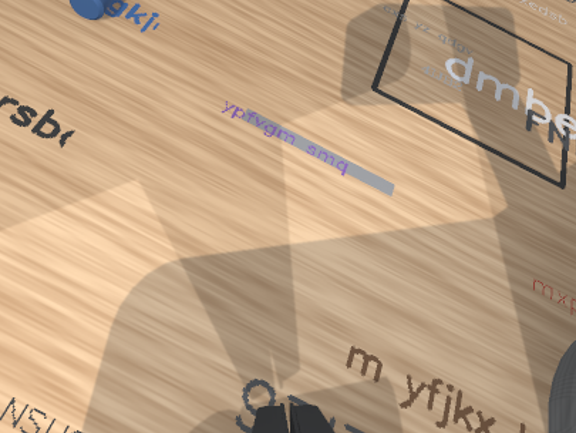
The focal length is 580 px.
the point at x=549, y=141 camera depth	19.5 centimetres.
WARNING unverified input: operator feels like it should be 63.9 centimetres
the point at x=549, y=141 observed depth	19.5 centimetres.
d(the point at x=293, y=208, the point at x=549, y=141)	9.9 centimetres.
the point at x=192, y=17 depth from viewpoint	16.8 centimetres.
